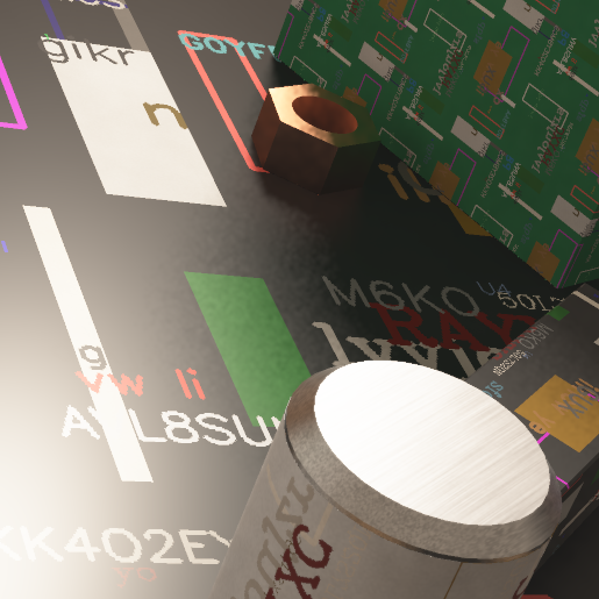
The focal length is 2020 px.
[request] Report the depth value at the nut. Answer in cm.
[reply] I'd say 70.1 cm.
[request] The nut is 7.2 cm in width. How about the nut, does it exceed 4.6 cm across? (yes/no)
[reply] yes
